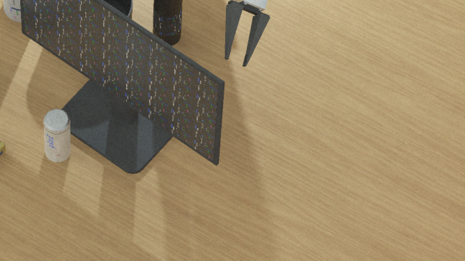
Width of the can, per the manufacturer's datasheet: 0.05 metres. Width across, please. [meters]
Based on your figure, 0.05m.
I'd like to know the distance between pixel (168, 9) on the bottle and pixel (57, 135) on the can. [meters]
0.35m
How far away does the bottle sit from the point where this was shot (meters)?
It's 5.06m away.
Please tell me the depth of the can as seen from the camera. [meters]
It's 4.94m away.
